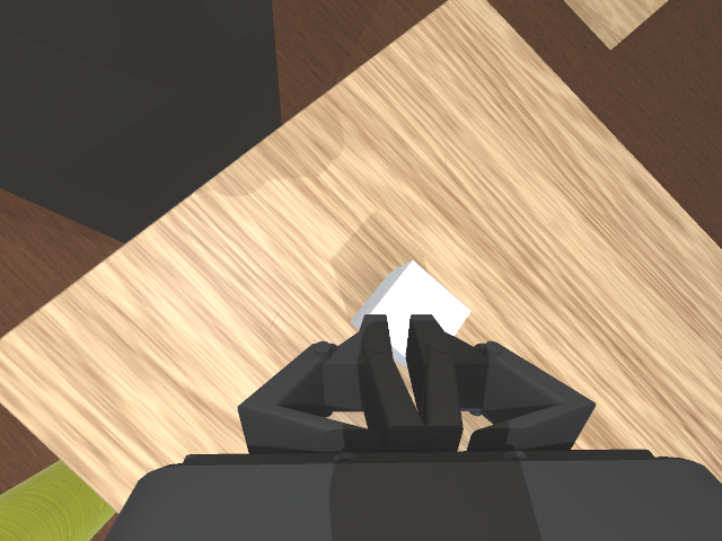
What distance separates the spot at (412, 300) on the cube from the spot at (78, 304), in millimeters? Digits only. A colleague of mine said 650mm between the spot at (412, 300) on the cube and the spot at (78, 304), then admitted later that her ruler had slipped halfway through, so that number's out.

219

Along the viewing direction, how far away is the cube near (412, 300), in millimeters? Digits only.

192

